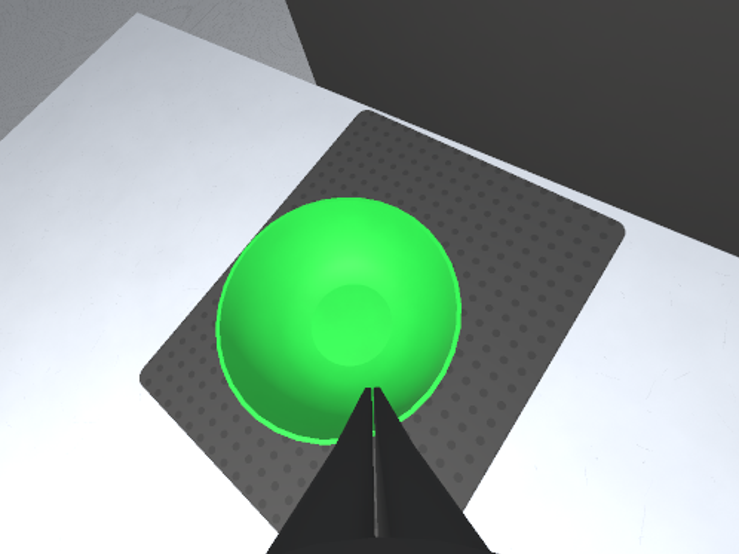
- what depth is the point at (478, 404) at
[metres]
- 0.268 metres
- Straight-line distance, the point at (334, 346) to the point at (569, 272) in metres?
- 0.212 metres
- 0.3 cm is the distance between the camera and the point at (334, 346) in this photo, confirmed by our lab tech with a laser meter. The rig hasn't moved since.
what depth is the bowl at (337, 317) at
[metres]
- 0.308 metres
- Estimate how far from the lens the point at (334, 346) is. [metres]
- About 0.3 metres, going by the photo. Is 0.3 cm a typo?
